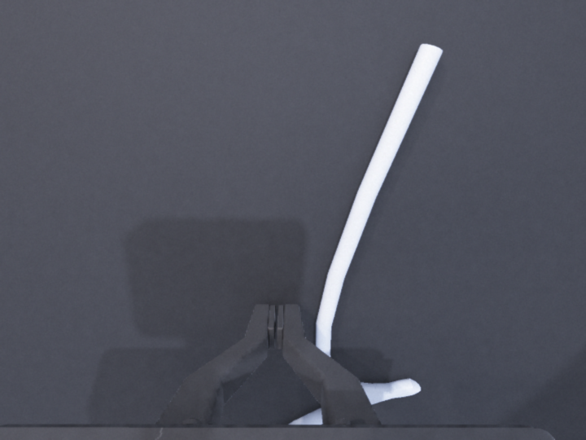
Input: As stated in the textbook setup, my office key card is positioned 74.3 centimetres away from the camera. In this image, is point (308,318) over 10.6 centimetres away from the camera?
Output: yep
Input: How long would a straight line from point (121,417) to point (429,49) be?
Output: 21.5 centimetres
